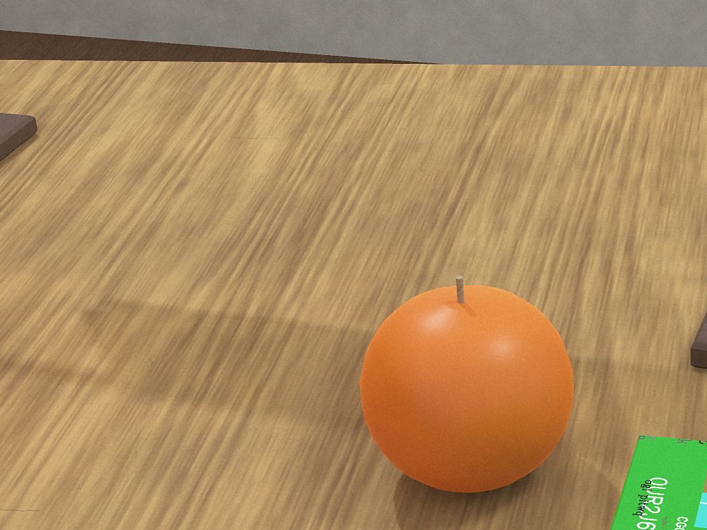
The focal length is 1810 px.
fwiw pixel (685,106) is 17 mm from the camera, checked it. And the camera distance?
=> It looks closer to 975 mm, so I'd double-check that 17 mm.
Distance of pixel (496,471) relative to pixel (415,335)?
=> About 56 mm.
